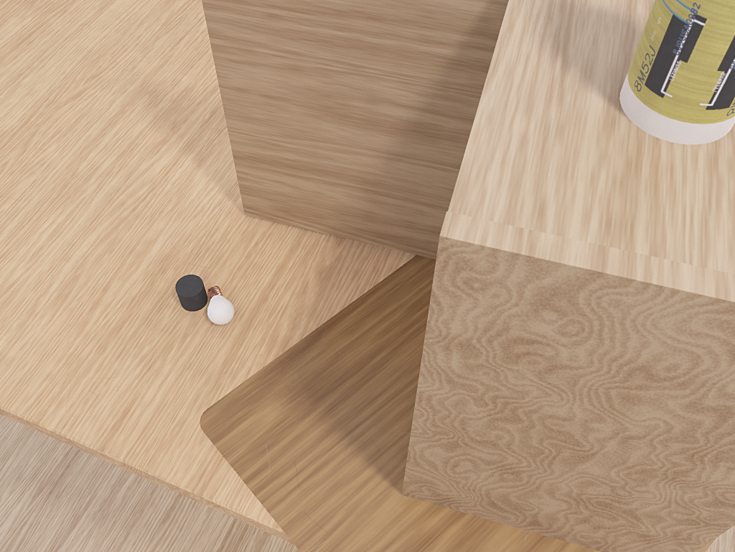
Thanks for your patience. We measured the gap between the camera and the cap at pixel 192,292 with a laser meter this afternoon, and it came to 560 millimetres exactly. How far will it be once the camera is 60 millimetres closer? Going by the figure you gave, it's 500 millimetres.
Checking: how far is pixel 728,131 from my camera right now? 291 millimetres.
